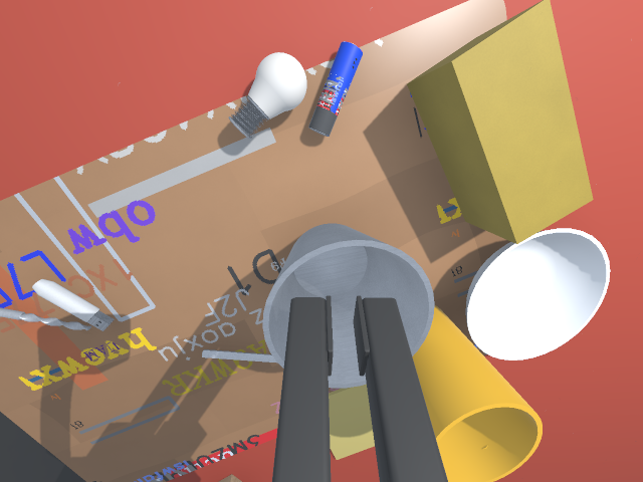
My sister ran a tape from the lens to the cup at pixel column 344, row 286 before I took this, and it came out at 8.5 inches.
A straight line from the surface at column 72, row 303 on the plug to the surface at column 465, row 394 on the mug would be 10.2 inches long.
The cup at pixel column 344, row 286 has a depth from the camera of 8.5 inches.
